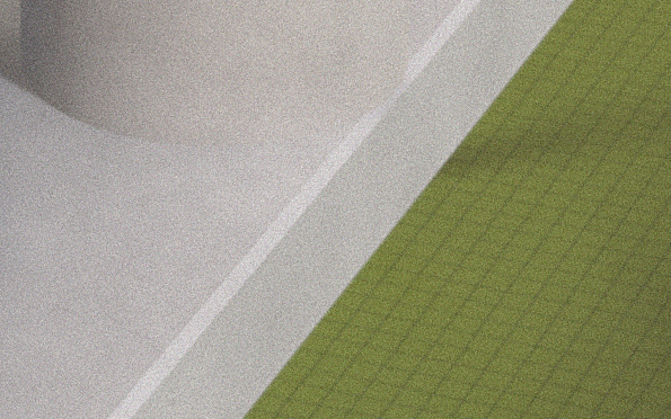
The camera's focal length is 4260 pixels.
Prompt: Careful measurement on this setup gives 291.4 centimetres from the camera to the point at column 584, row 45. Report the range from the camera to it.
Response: 291.4 centimetres

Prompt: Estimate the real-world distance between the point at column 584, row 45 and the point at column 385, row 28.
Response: 216.7 centimetres

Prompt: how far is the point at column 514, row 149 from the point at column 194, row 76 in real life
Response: 204.3 centimetres

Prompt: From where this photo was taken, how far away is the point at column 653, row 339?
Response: 256 centimetres

